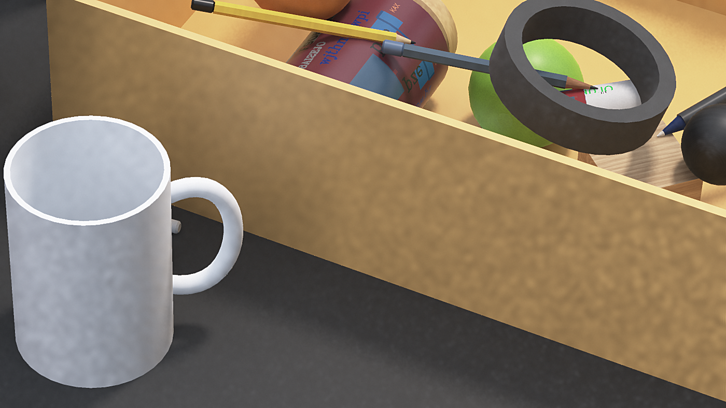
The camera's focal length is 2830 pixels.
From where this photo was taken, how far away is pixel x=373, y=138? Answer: Approx. 1.43 m.
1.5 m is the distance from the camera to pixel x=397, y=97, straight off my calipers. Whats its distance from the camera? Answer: 1.5 m.
